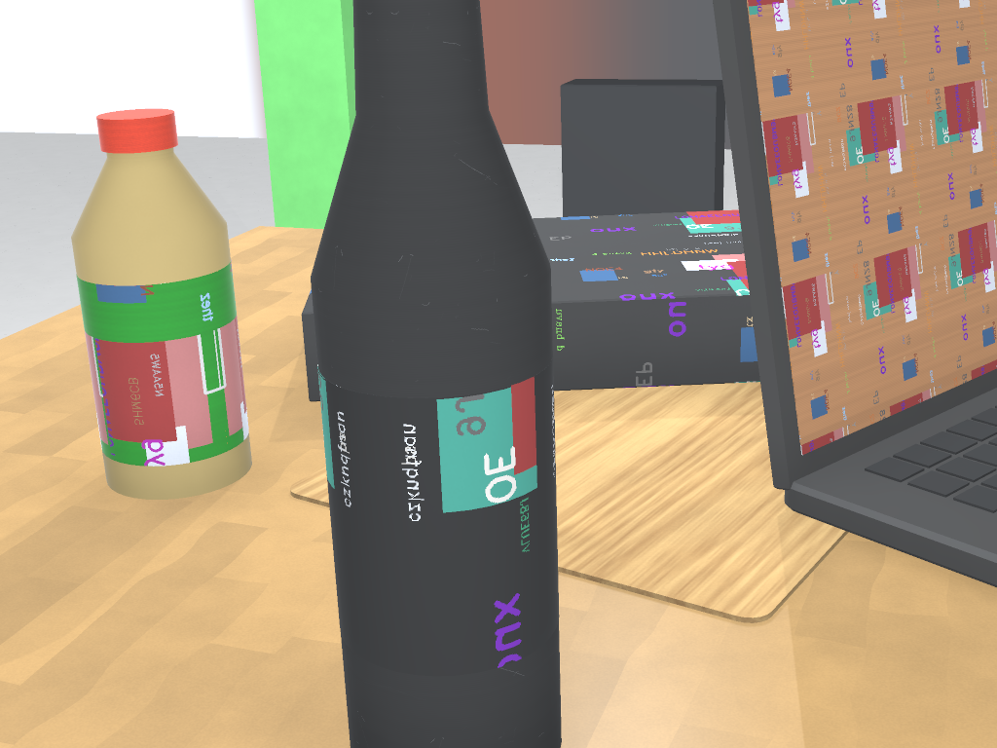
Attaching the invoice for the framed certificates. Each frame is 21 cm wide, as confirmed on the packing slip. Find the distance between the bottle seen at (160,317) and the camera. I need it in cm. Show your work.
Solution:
Actual size ≈ 6.0 cm
Edge pixels: (81, 313), (234, 292)
Size in the image = √((234 - 81)² + (313 - 292)²) = 154 px
Focal length ≈ 1310 px
Distance from the camera = focal length · actual size / size in the image = 1310 · 6.0 / 154 = 51.0 cm
